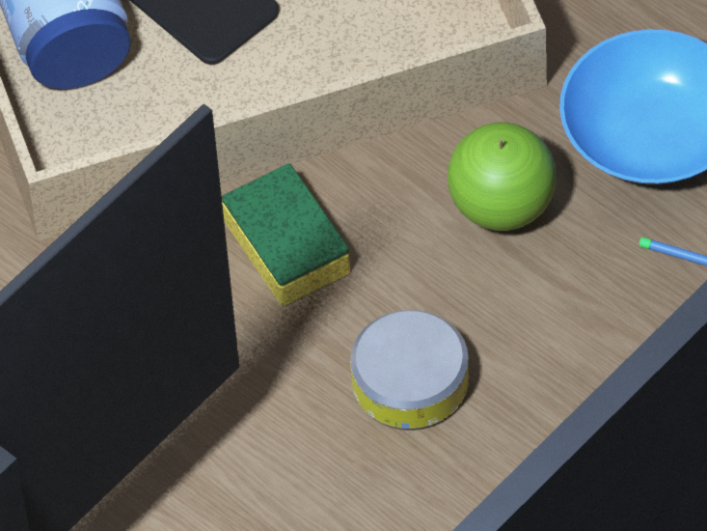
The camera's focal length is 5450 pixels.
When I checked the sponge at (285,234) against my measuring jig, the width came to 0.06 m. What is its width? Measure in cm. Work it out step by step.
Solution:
Physical size = 6.0 cm (from the question)
So the width is 6.0 cm.
